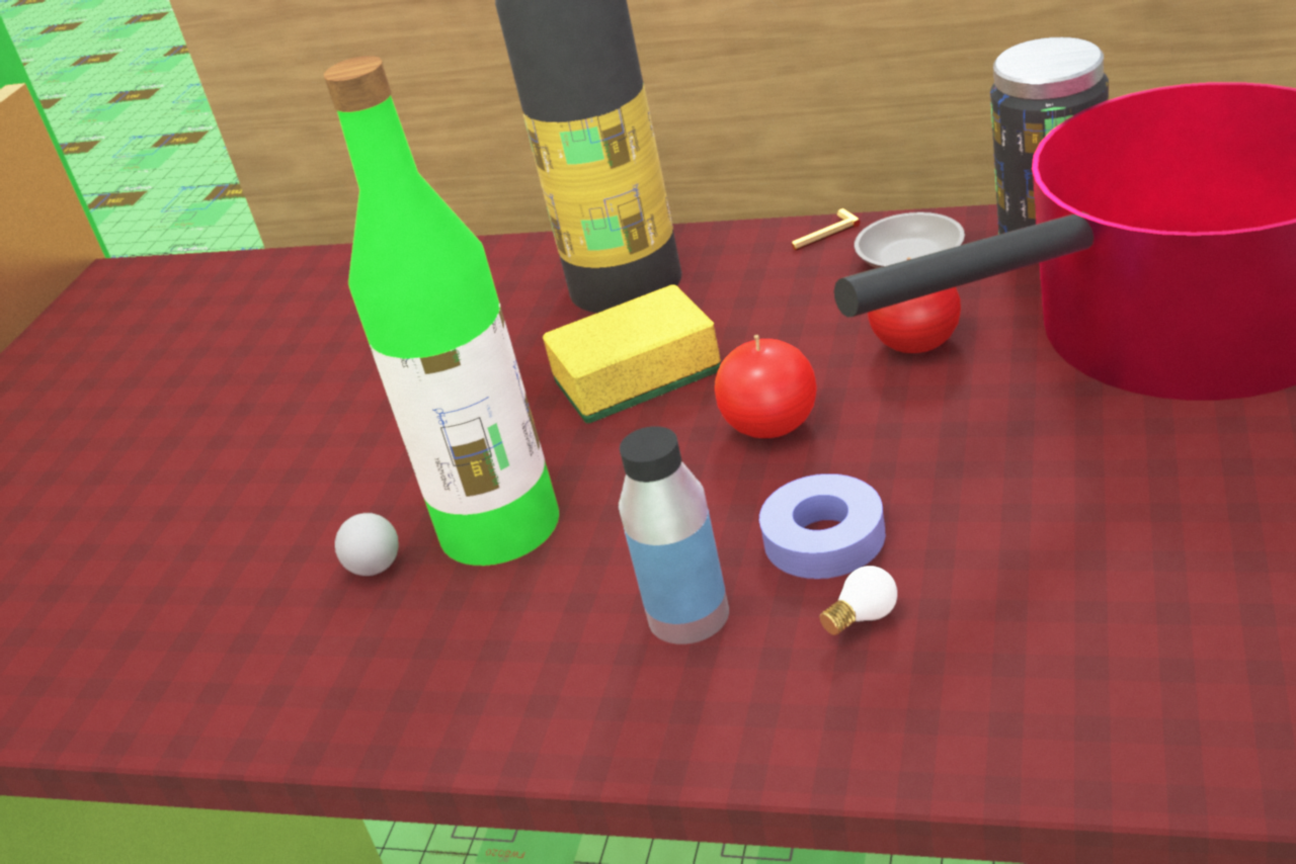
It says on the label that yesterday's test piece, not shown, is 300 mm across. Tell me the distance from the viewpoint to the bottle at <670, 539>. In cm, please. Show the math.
Real size ≈ 4.4 cm
Opposite edges: (629, 545), (711, 524)
Apparent size = sqrt((711 - 629)^2 + (545 - 524)^2) = 85 px
Focal length ≈ 1470 px
Depth = focal length * real size / apparent size = 1470 * 4.4 / 85 = 76.1 cm
